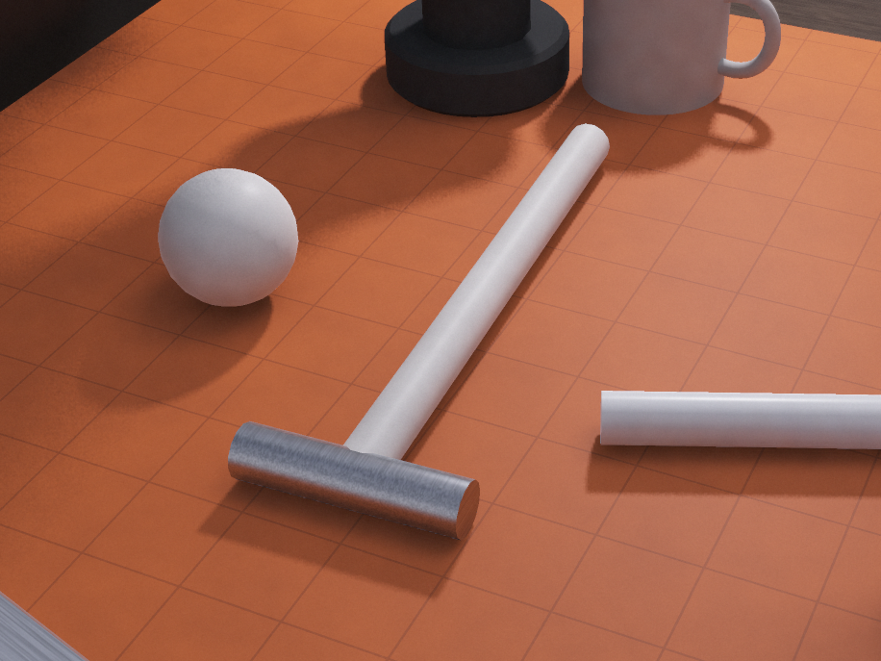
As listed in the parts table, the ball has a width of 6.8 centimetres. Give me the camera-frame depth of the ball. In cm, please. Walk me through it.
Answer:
Physical size = 6.8 cm (as stated)
Edge pixels: (179, 188), (277, 287)
Size in pixels = sqrt((277 - 179)^2 + (287 - 188)^2) = 139 px
Focal length: about 1580 px
Distance = focal length * physical size / size in pixels = 1580 * 6.8 / 139 = 77.3 cm
